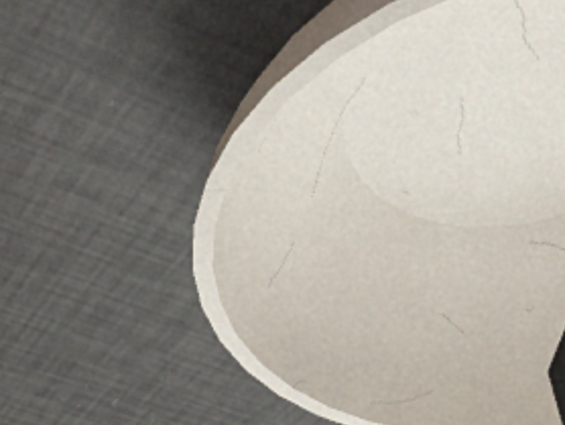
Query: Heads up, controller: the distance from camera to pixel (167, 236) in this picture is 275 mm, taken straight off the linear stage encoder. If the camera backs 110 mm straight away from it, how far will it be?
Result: 385 mm
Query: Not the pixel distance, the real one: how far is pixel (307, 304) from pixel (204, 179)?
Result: 35 mm
